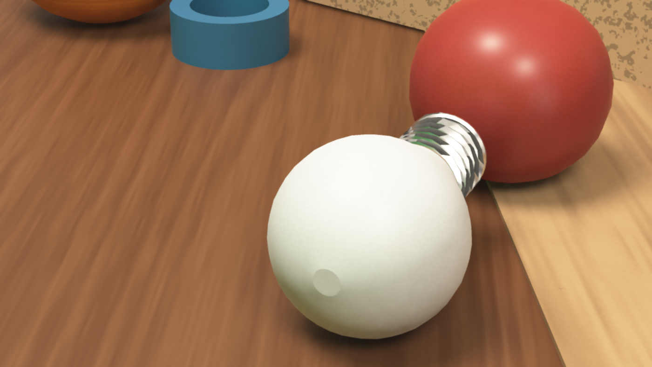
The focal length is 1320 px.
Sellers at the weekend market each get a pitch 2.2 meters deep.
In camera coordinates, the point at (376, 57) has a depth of 0.53 meters.
